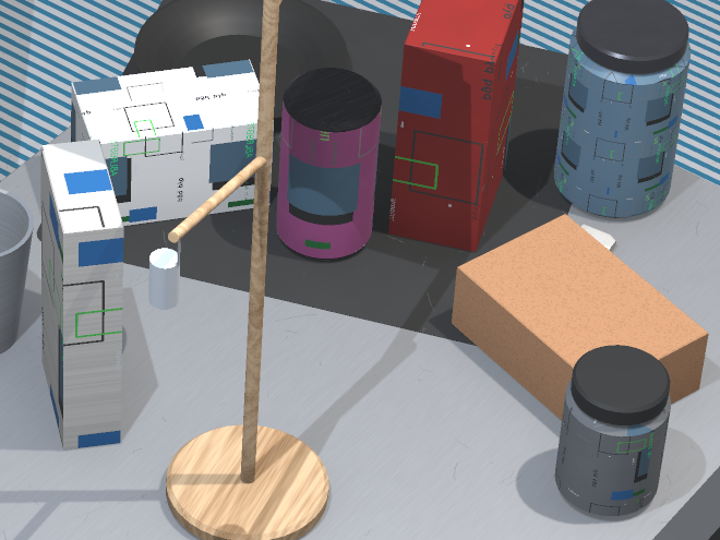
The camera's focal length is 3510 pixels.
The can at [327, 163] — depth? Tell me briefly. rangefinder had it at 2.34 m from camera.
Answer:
You said it's 2.34 m.
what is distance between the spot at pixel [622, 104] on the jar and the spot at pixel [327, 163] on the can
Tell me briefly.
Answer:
It comes to 0.21 m.
